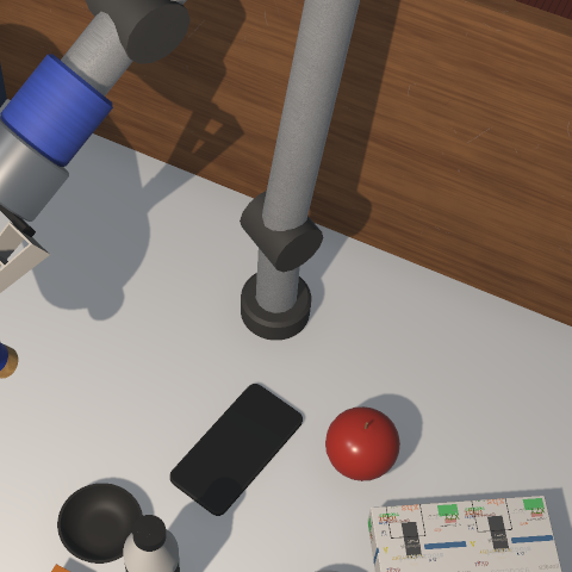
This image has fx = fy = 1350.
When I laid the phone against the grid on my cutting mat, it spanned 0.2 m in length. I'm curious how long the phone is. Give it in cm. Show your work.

True span ≈ 20.0 cm, as given
No estimate is needed, so the answer is 20.0 cm.
